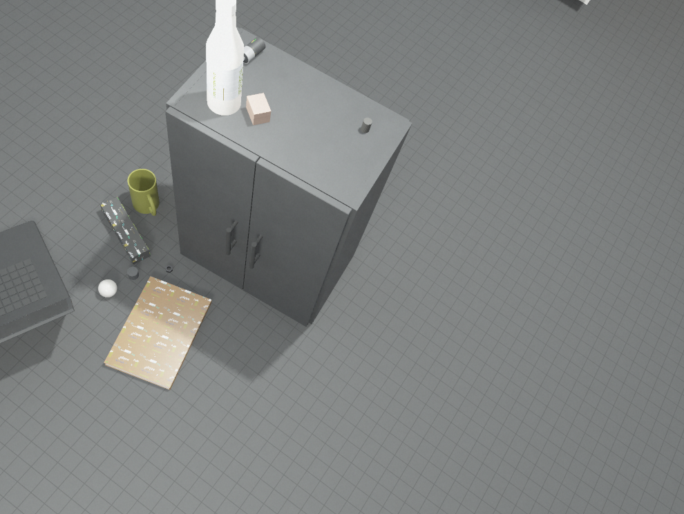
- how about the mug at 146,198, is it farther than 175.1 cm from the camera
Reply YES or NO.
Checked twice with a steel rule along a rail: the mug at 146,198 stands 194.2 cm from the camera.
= YES
